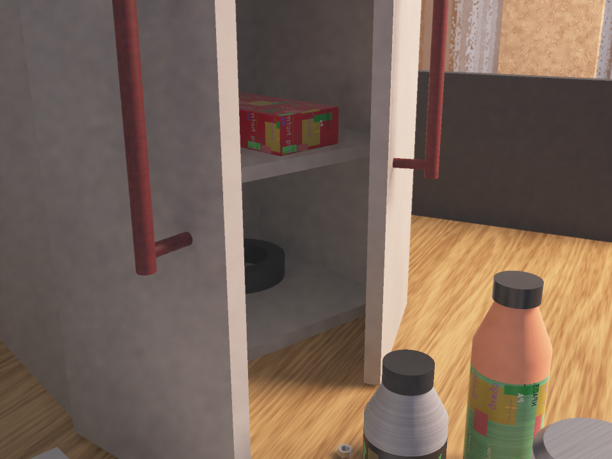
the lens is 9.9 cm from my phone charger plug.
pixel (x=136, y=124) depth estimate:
33.8 cm
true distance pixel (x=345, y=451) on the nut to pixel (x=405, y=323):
21.8 cm
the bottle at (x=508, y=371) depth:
42.9 cm
